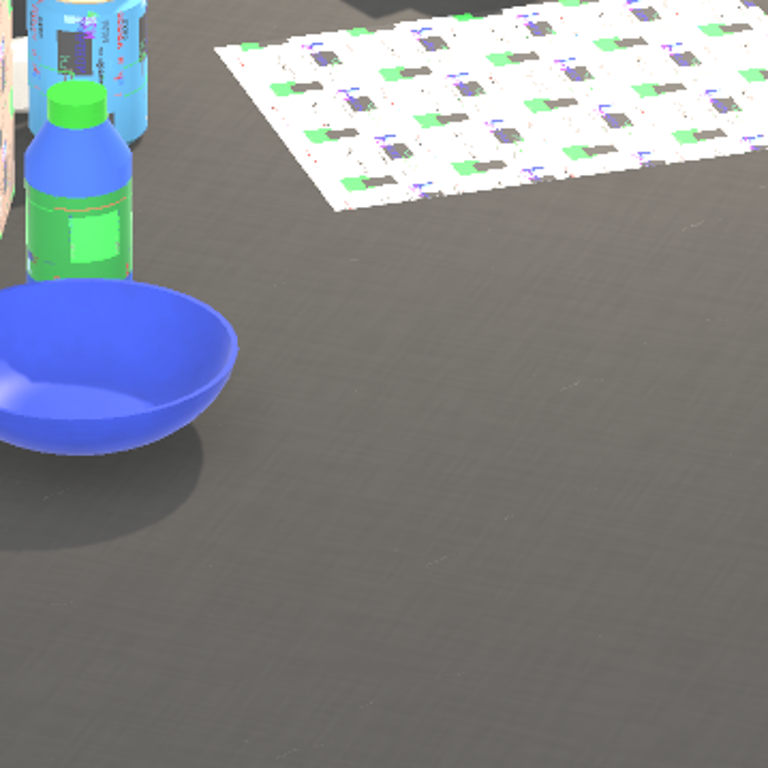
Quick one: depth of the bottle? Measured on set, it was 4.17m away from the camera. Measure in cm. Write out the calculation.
Distance = 417.0 cm (given)
So the depth is 417.0 cm.
